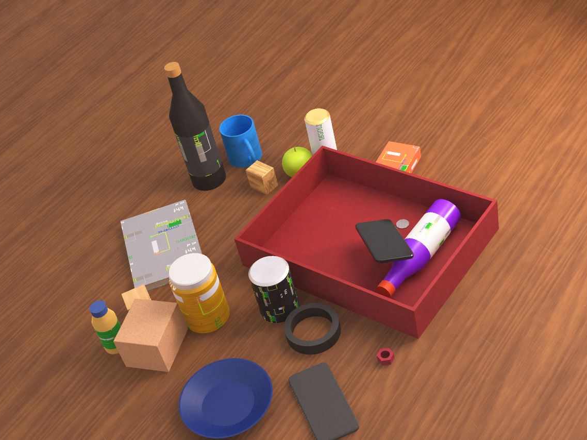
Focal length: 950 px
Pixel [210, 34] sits 2.52 meters from the camera.
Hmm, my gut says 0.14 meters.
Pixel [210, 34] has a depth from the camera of 2.52 meters.
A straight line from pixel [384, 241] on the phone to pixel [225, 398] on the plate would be 0.4 meters long.
